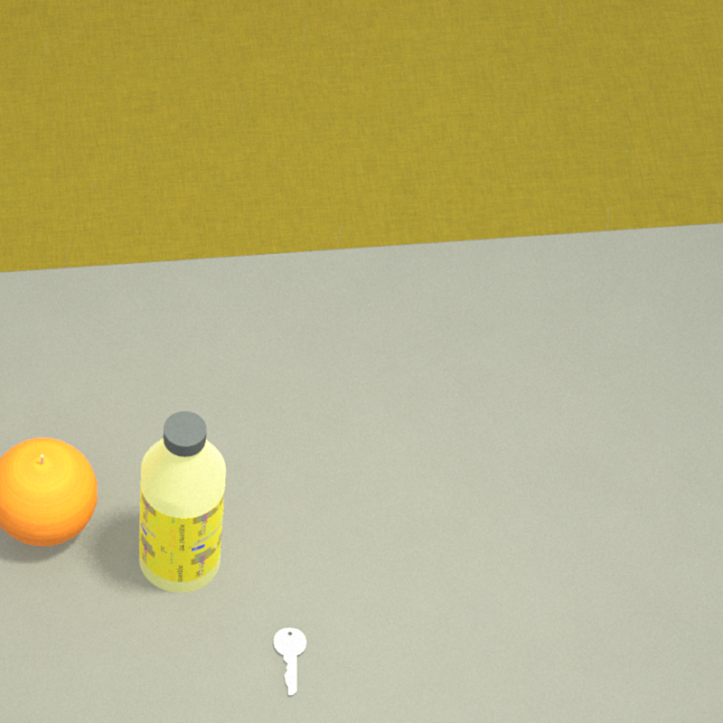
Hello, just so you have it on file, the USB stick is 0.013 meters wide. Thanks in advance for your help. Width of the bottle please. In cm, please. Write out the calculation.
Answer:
Depth ≈ 216.8 cm
Edges: (140, 500), (223, 503)
Apparent size = sqrt((223 - 140)^2 + (503 - 500)^2) = 83 px
Focal length ≈ 3060 px
Physical size = depth * apparent size / focal length = 216.8 * 83 / 3060 = 5.9 cm
